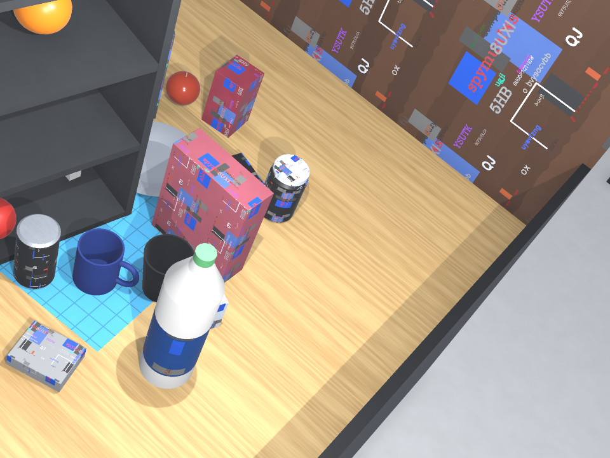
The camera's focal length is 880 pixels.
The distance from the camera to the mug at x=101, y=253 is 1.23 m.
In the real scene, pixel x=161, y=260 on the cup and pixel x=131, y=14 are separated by 0.34 m, point to point.
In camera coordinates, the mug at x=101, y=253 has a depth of 1.23 m.
